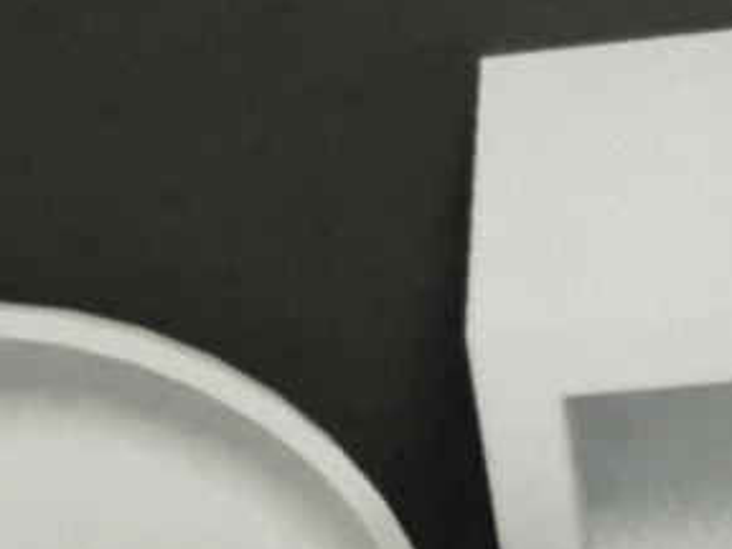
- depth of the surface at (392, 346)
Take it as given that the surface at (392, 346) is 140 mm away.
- 140 mm.
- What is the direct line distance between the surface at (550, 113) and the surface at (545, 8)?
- 15 mm
